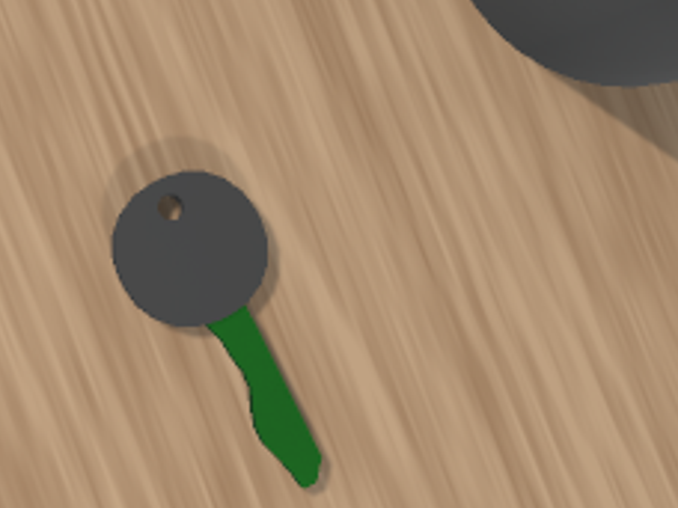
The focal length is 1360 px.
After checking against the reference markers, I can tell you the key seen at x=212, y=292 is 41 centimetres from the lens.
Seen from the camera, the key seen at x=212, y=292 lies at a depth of 41 centimetres.
